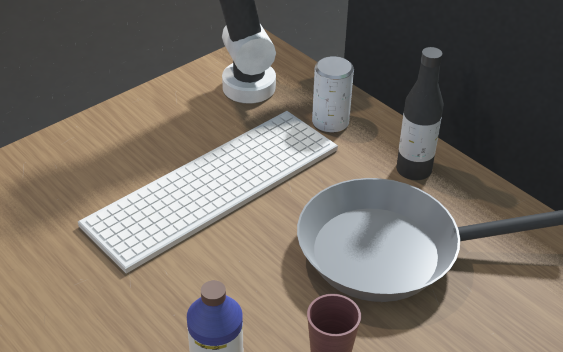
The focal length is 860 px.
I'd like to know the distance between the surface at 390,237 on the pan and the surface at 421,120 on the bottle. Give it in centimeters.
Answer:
19 cm
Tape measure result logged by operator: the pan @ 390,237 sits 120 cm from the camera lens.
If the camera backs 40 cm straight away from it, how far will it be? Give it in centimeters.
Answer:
160 cm
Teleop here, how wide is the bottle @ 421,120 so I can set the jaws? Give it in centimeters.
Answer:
5 cm
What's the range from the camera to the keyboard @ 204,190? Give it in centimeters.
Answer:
125 cm
